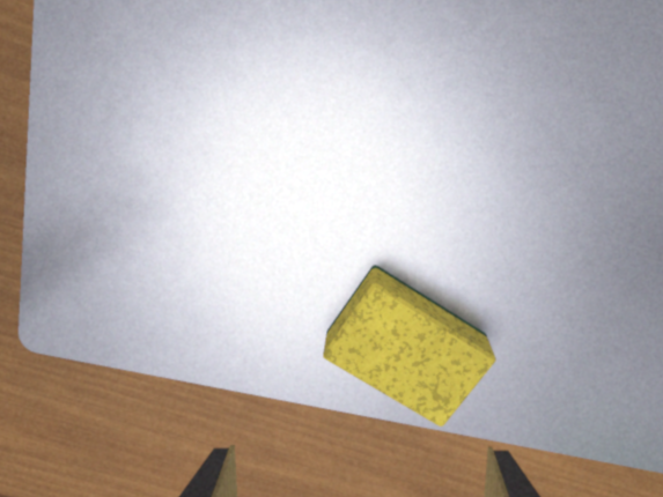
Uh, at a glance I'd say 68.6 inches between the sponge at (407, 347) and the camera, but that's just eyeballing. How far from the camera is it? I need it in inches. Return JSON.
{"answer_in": 15.3}
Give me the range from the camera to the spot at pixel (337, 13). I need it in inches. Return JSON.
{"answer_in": 14.5}
